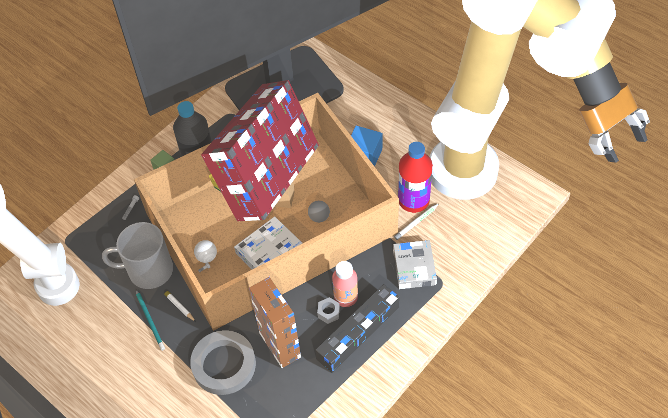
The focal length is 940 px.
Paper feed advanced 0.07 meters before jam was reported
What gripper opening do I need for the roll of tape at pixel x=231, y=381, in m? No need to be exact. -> 0.1 meters
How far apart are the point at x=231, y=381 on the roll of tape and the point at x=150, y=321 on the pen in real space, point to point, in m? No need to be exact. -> 0.2 meters
